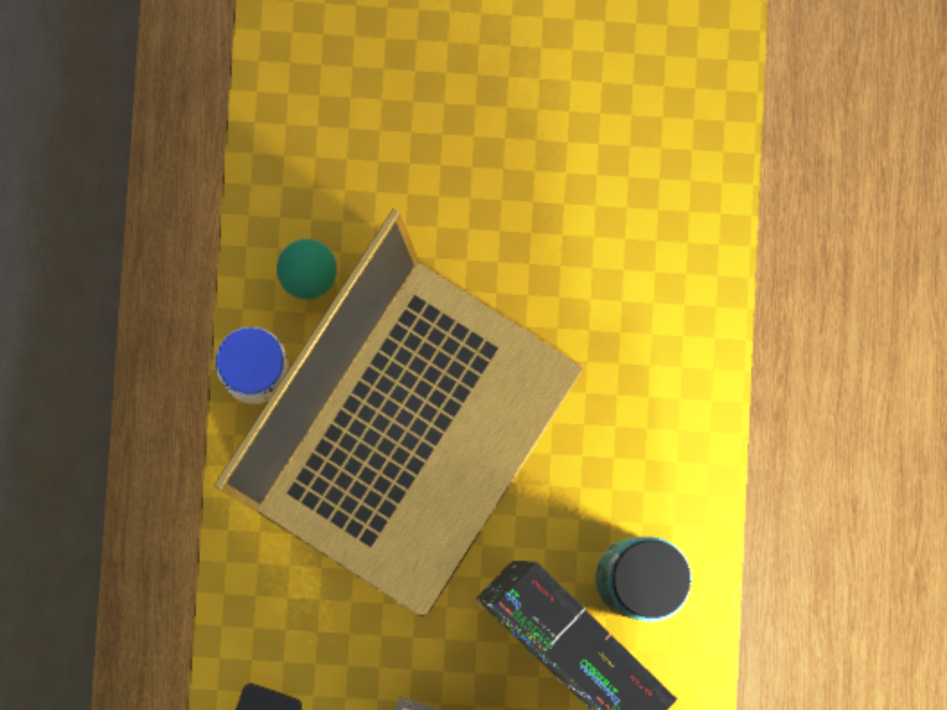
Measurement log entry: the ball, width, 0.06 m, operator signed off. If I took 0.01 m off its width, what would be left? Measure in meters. Going by the figure you gave, it's 0.05 m.
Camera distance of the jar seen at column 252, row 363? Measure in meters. It's 1.83 m away.
